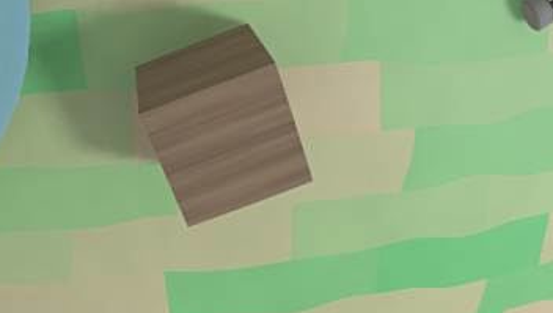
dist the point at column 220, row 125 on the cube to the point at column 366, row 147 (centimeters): 10
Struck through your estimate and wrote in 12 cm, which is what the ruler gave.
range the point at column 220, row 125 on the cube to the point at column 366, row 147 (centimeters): 12
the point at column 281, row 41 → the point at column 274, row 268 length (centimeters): 14
